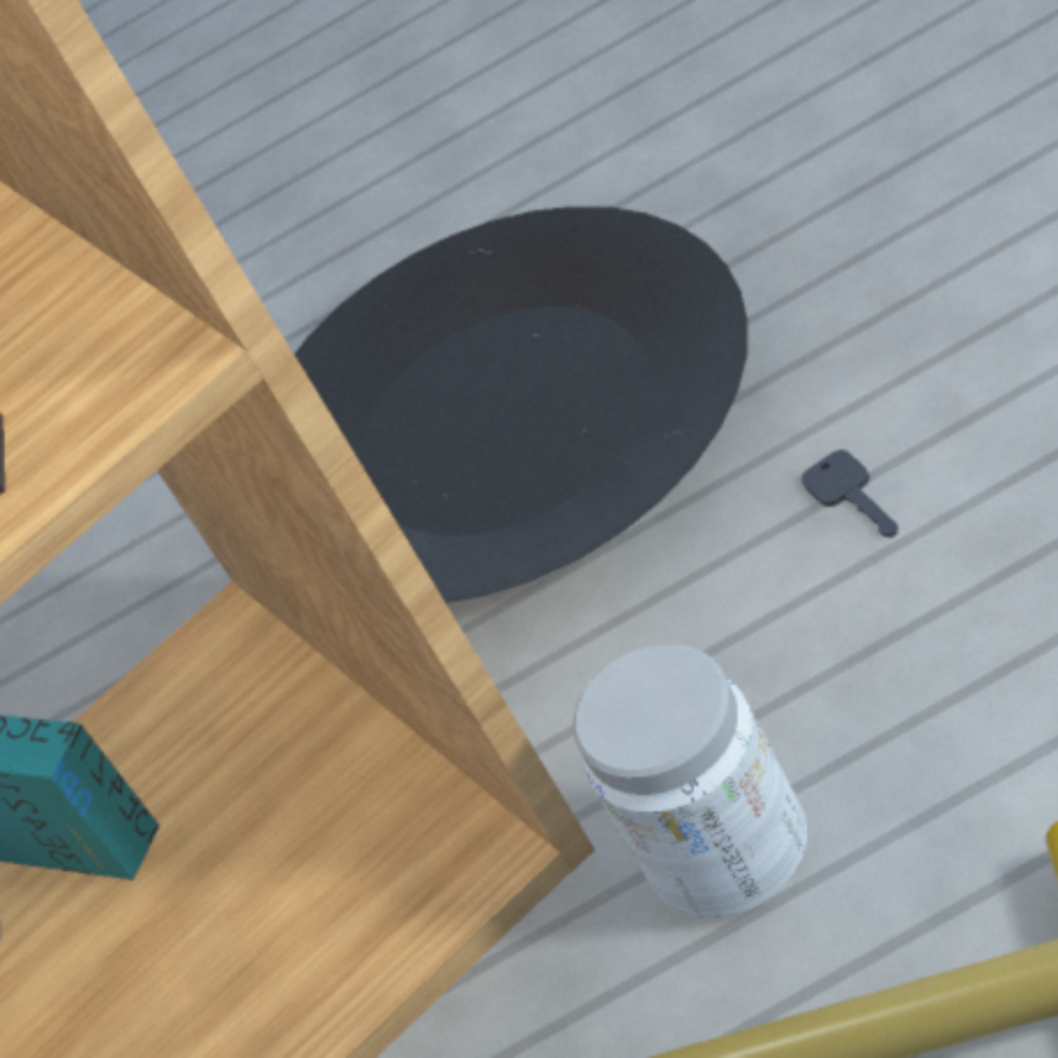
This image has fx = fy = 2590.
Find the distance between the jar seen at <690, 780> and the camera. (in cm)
95.1
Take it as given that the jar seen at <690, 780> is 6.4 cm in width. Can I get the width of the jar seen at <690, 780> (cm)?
6.4
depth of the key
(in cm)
114
